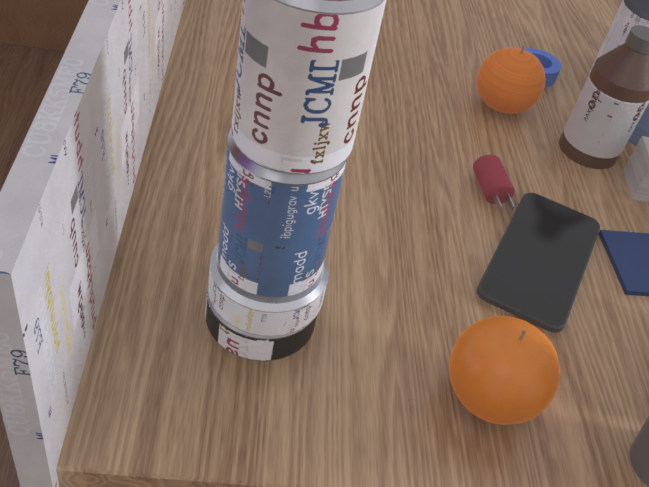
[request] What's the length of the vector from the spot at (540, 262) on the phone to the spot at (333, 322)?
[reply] approximately 20.4 cm
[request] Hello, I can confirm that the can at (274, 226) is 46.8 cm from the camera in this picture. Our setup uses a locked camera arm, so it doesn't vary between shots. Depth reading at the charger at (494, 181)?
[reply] approximately 72.7 cm
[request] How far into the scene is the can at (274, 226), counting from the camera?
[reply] 46.8 cm
